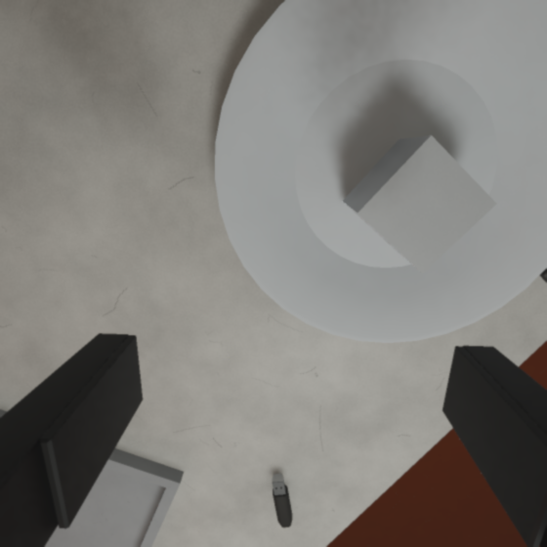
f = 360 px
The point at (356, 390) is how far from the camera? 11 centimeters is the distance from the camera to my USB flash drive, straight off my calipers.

23.5 centimeters

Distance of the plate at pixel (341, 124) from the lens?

18.1 centimeters

